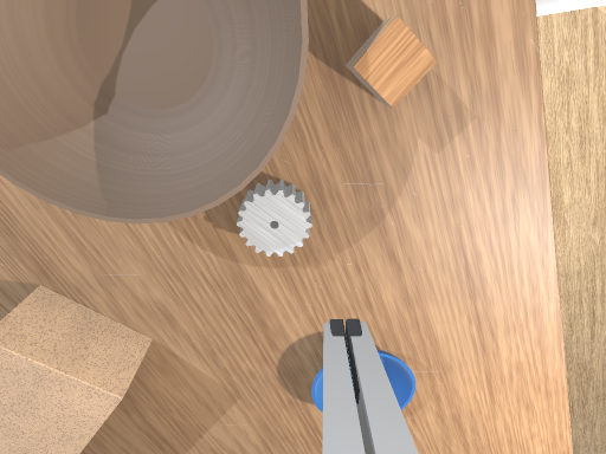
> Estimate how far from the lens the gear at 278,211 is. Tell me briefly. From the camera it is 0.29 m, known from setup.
It's 0.29 m away.
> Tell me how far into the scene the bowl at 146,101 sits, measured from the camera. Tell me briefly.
0.27 m from the camera.
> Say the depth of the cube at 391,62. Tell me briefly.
The depth is 0.229 m.
